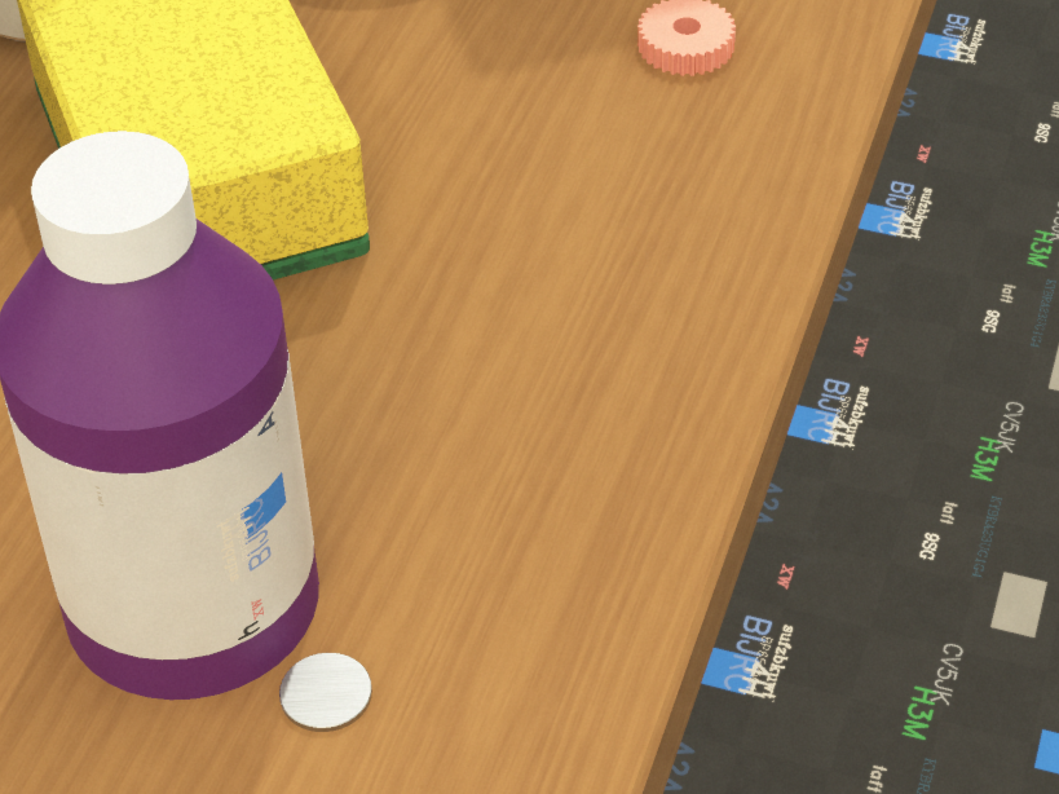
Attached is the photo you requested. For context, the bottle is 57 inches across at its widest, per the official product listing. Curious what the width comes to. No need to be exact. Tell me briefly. Roughly 2 inches. The 57 inches figure must have the wrong number or unit.
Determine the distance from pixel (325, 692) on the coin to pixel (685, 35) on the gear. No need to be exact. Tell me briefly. That's roughly 10 inches.
